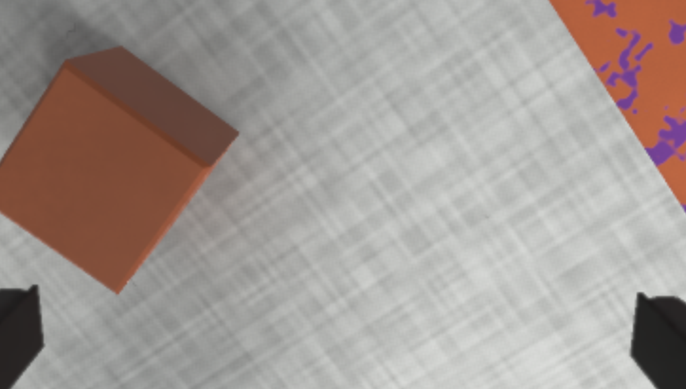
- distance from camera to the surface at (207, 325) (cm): 25.8
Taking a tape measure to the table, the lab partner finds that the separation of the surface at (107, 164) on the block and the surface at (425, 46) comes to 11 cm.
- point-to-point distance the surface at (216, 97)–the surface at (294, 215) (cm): 5
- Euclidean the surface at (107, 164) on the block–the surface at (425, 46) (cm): 11
